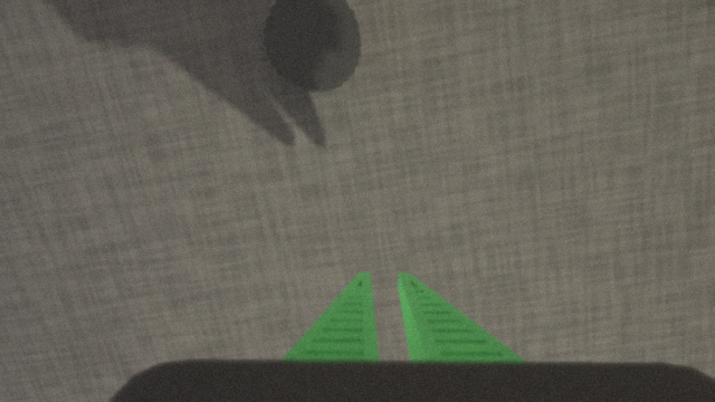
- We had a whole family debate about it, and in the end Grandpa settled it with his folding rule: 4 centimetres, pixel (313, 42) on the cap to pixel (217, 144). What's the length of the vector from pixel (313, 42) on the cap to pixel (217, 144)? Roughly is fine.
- 4 centimetres
